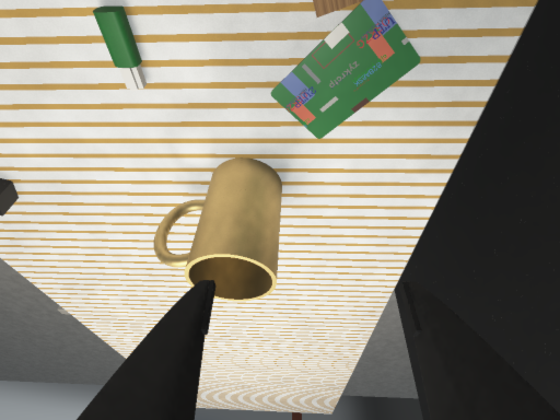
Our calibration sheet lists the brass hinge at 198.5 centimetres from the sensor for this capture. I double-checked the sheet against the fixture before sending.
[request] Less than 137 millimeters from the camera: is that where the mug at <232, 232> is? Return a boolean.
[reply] false
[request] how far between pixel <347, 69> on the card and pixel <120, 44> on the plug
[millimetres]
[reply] about 141 millimeters
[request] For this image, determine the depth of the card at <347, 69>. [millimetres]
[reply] about 203 millimeters
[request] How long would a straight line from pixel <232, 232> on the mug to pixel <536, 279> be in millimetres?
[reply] about 635 millimeters
